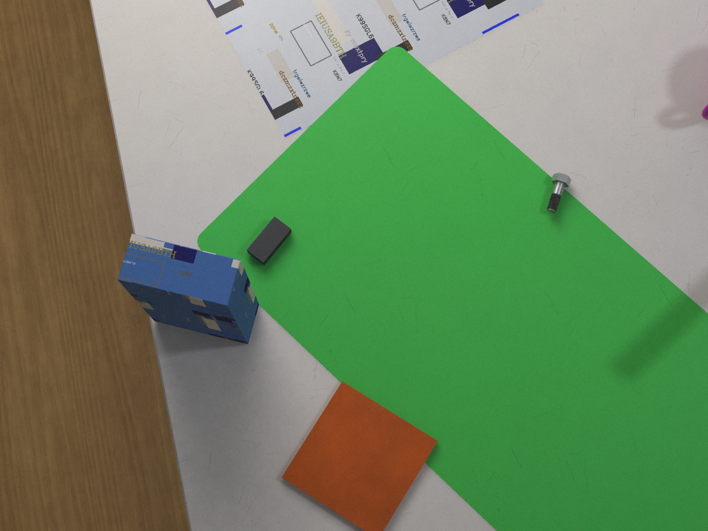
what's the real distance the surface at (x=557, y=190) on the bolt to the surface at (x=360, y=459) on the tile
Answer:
About 31.6 cm.
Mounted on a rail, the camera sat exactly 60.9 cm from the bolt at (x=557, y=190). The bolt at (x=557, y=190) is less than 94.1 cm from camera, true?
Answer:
Yes.
